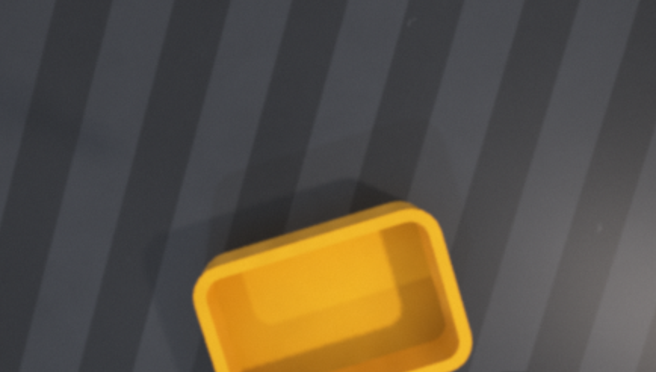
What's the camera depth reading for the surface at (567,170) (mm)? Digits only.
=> 274
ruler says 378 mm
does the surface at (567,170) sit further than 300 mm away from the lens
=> yep
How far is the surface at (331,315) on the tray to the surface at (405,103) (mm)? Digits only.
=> 149
